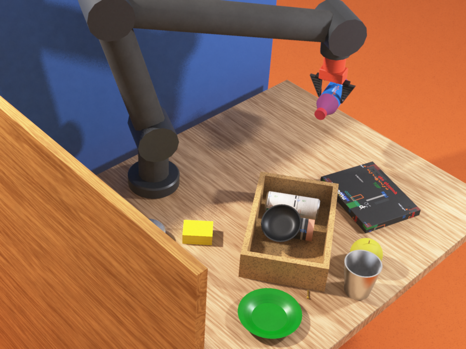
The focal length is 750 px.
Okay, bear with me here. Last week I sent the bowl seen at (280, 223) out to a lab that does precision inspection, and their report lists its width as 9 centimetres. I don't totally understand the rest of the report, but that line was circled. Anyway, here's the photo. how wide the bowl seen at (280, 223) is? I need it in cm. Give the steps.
Real span: about 9.0 cm (given)
Answer: 9.0 cm
